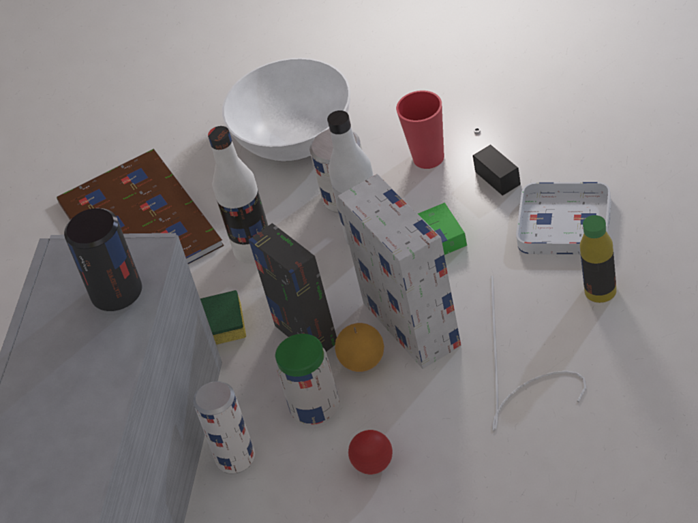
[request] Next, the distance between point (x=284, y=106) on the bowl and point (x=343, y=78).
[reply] 0.12 m
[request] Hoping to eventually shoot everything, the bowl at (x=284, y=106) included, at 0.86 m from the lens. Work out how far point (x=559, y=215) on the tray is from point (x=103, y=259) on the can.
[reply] 0.72 m
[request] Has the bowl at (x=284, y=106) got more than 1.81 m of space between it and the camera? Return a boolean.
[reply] True
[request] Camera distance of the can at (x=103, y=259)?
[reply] 2.06 m
